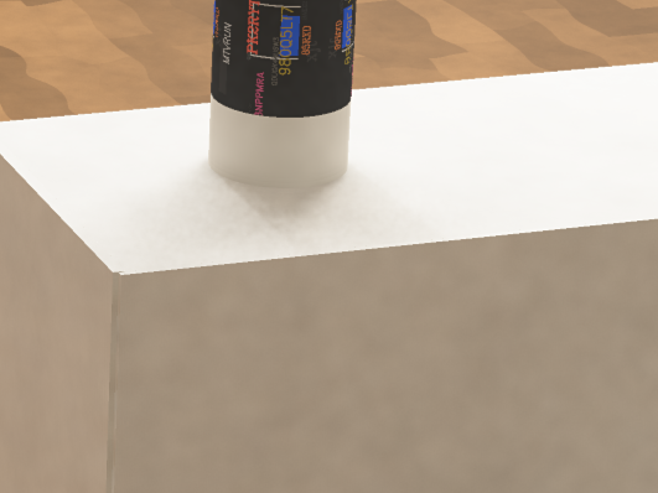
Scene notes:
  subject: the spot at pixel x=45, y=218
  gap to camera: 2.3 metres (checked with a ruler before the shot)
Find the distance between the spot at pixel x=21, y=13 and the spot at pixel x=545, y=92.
Around 1.26 metres
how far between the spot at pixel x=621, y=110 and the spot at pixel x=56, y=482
Around 0.41 metres
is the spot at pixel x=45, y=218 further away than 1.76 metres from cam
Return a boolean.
True
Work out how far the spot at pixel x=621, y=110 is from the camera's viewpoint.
Around 2.48 metres
